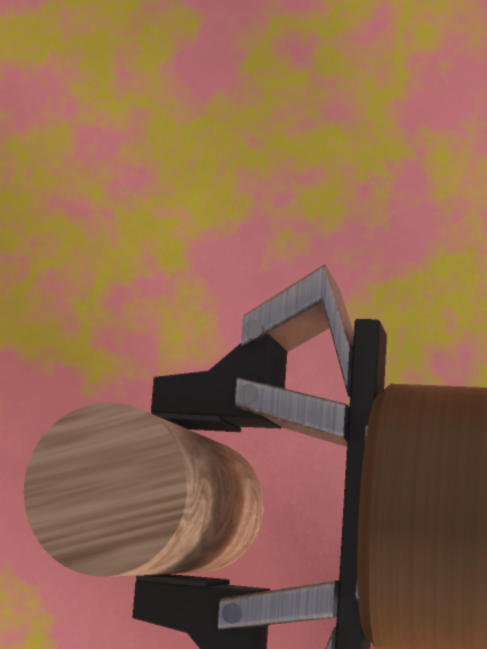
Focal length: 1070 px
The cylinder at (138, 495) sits 220 millimetres from the camera.
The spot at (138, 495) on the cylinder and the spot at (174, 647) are 312 millimetres apart.
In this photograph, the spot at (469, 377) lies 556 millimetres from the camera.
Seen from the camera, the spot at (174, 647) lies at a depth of 545 millimetres.
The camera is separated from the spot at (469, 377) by 556 millimetres.
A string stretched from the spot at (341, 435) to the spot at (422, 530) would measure 34 millimetres.
